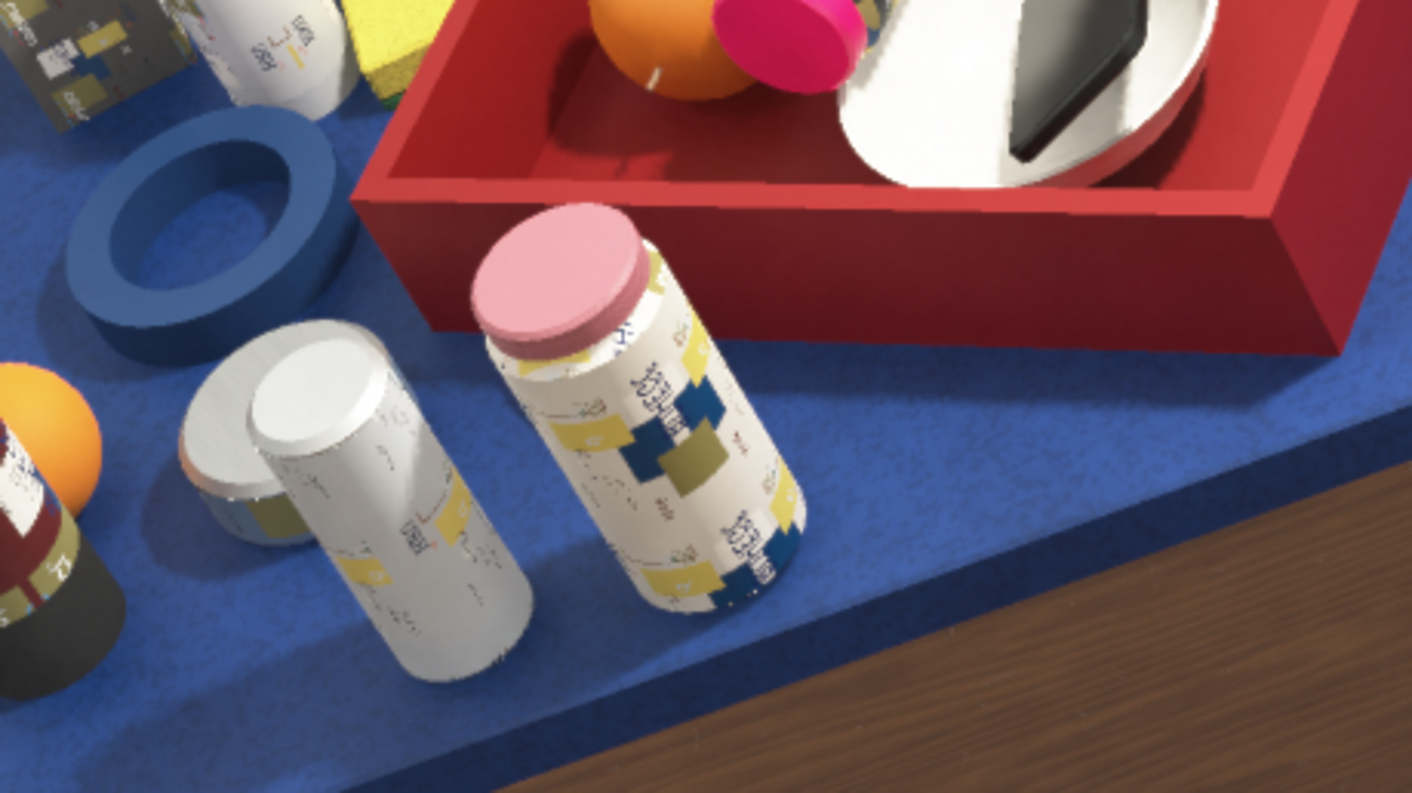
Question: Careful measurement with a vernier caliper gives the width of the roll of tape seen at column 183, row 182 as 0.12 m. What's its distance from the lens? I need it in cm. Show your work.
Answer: True size ~ 12.0 cm (as stated)
Edges: (87, 311), (340, 159)
Size in pixels = sqrt((340 - 87)**2 + (311 - 159)**2) = 295 px
Focal length ~ 7070 px
Distance = focal length * true size / size in pixels = 7070 * 12.0 / 295 = 287.6 cm
